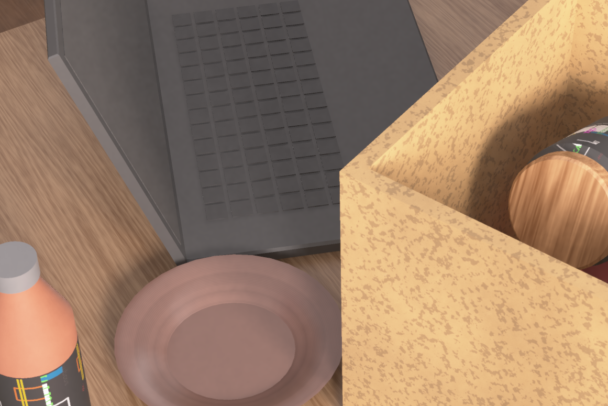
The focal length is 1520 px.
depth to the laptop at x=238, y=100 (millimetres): 1235
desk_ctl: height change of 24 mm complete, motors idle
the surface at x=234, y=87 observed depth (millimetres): 1248
